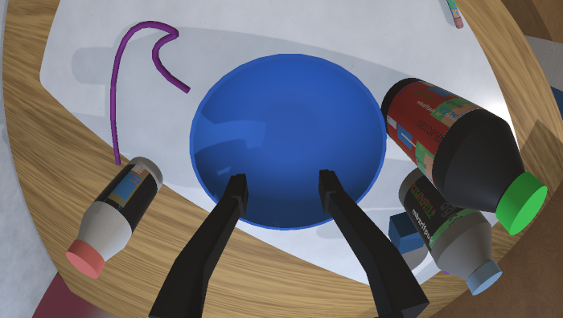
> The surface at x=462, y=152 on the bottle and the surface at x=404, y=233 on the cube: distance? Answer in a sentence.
Measured point to point, the surface at x=462, y=152 on the bottle and the surface at x=404, y=233 on the cube are 164 mm apart.
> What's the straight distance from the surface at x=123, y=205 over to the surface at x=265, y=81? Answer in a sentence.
In the real scene, the surface at x=123, y=205 and the surface at x=265, y=81 are separated by 150 mm, point to point.
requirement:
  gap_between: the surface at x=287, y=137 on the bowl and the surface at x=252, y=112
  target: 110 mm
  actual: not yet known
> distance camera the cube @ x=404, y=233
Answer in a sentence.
The distance from the camera to the cube @ x=404, y=233 is 226 mm.
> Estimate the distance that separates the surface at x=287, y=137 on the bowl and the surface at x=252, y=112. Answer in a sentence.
Measured in 3D, the distance from the surface at x=287, y=137 on the bowl to the surface at x=252, y=112 is 36 mm.
